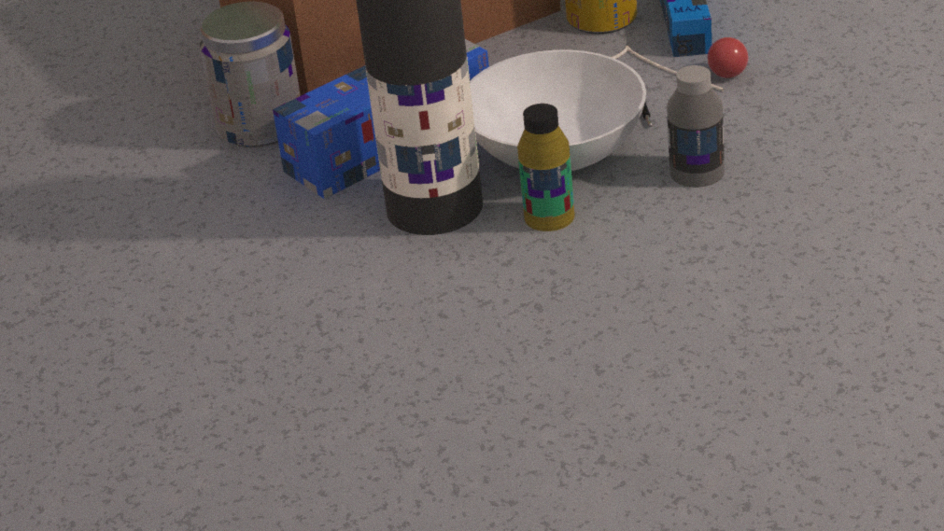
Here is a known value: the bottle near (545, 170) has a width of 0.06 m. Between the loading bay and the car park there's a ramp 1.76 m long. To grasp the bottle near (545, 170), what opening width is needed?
0.06 m.
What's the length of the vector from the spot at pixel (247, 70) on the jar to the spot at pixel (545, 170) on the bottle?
0.45 m.
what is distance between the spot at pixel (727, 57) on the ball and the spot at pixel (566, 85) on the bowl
0.22 m.
